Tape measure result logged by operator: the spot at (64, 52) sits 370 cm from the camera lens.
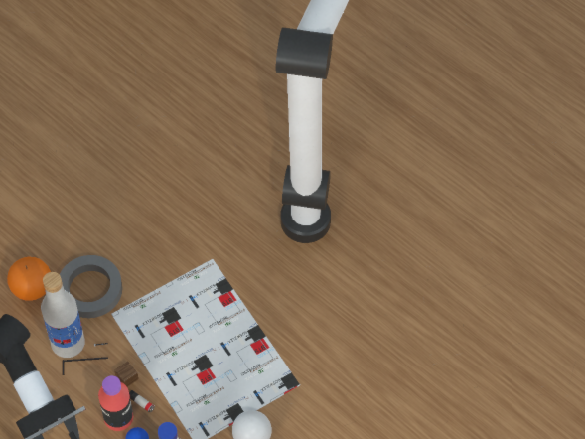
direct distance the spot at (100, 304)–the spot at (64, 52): 67 cm
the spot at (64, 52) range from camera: 370 cm
